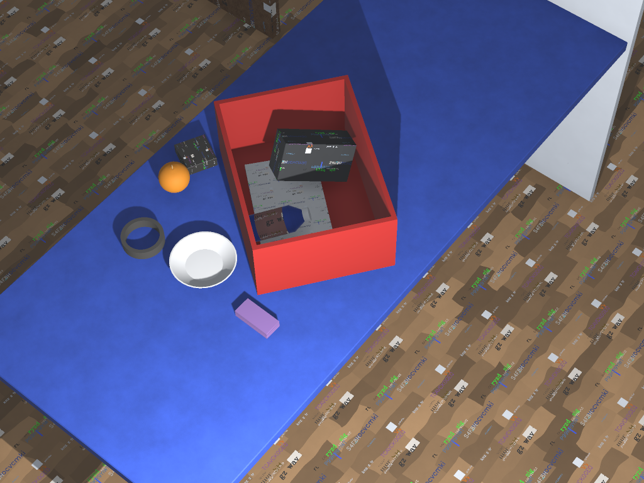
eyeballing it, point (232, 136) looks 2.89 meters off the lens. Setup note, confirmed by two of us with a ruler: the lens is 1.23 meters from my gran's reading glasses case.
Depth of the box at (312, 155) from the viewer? 2.75 meters
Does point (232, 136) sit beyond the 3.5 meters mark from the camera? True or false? false
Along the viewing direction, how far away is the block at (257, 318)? 2.63 meters
